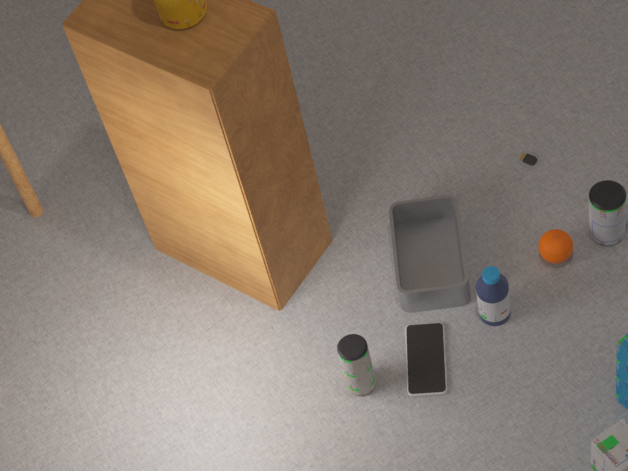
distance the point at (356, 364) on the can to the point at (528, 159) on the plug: 0.59 m
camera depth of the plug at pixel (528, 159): 3.06 m
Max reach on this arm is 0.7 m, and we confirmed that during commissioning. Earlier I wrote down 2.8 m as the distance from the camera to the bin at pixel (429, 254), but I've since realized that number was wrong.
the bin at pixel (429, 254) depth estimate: 2.98 m
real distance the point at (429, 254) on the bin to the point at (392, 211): 0.11 m
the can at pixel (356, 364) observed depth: 2.74 m
